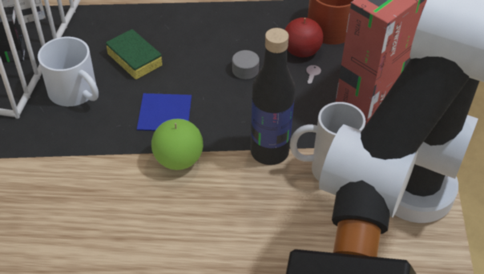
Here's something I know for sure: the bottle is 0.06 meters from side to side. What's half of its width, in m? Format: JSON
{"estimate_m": 0.03}
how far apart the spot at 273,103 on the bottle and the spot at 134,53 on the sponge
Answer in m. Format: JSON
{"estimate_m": 0.342}
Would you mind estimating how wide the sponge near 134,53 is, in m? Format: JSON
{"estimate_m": 0.063}
